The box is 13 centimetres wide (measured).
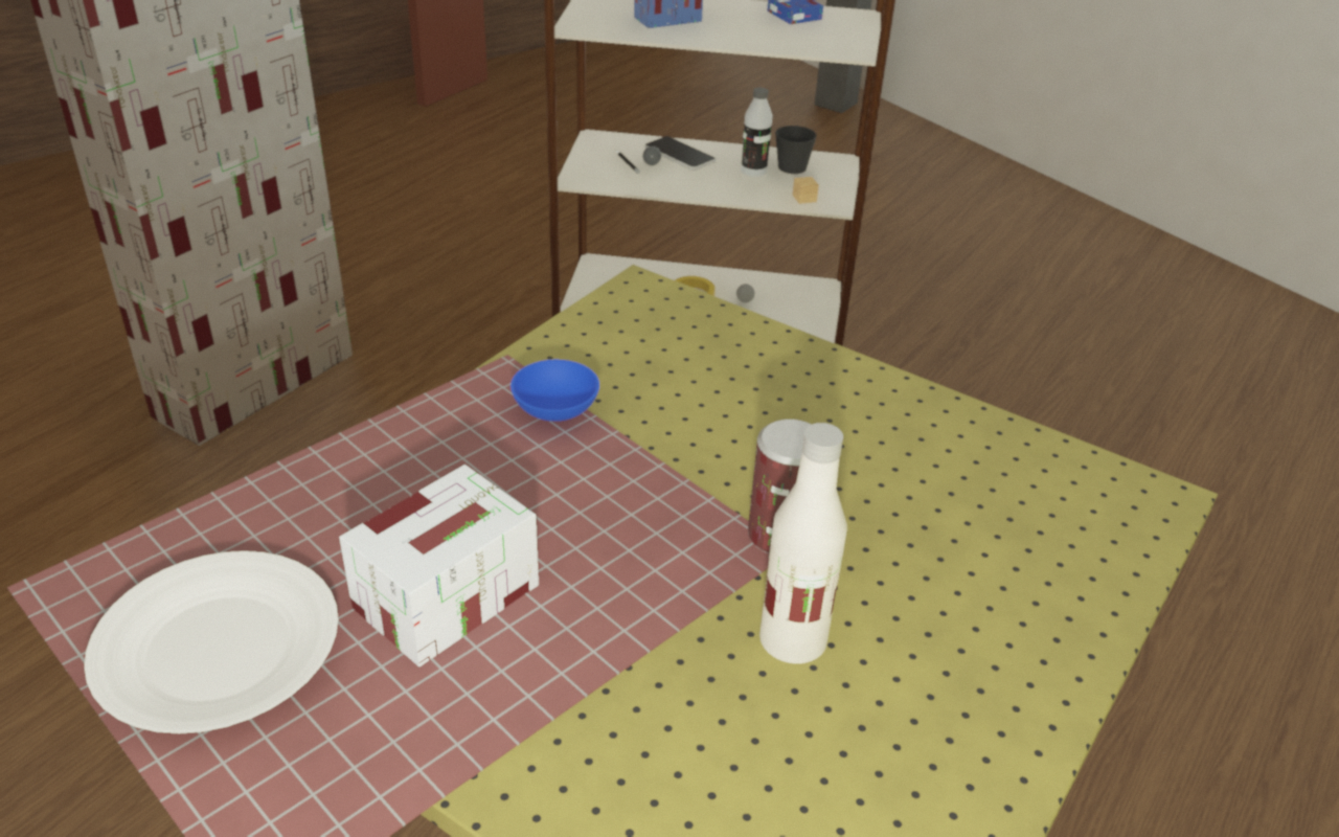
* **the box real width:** 13 centimetres.
